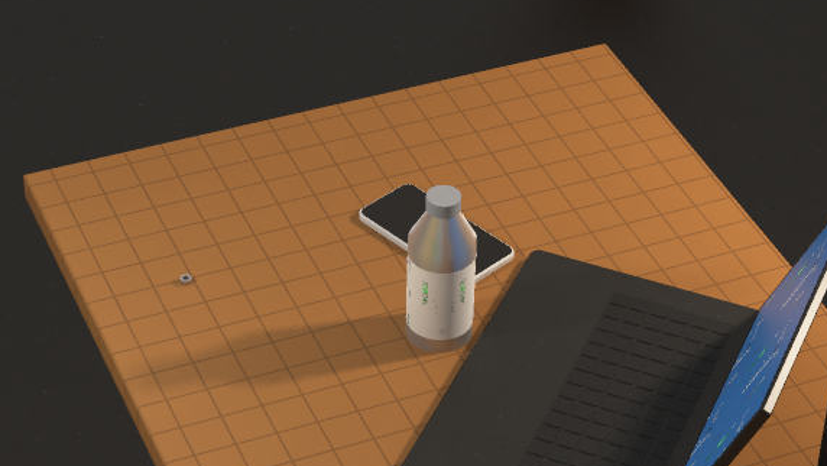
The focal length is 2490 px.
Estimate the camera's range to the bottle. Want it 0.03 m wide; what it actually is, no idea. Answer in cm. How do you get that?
True size: about 5.7 cm
Edge pixels: (408, 267), (475, 270)
Size in the image = sqrt((475 - 408)^2 + (270 - 267)^2) = 67 px
Depth = focal length * true size / size in the image = 2490 * 5.7 / 67 = 211.8 cm
